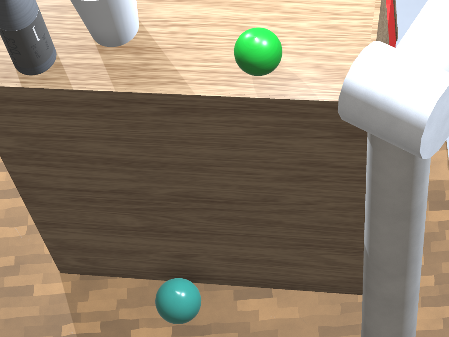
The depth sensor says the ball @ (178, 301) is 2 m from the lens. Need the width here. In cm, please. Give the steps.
Depth = 200.0 cm (your figure)
Opposite edges: (155, 301), (201, 301)
Size in the image = 201 - 155 = 46 px
Focal length ≈ 1400 px
Real size = depth * size in the image / focal length = 200.0 * 46 / 1400 = 6.6 cm
